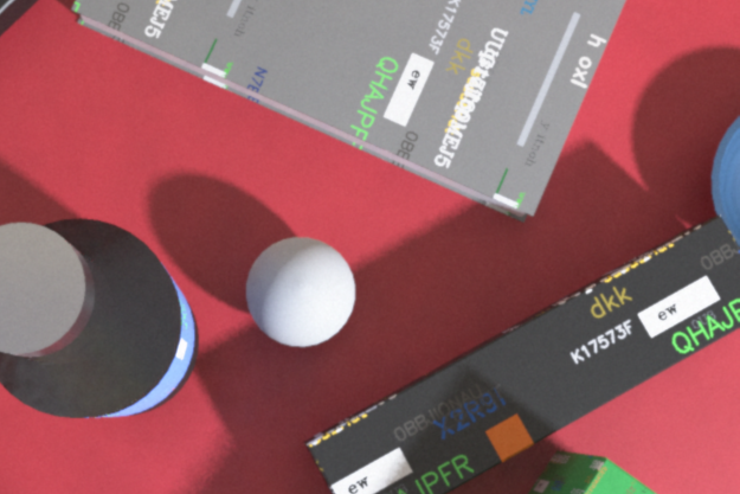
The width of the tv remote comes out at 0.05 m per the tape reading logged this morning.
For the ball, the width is 0.04 m.
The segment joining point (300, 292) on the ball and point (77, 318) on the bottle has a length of 0.2 m.
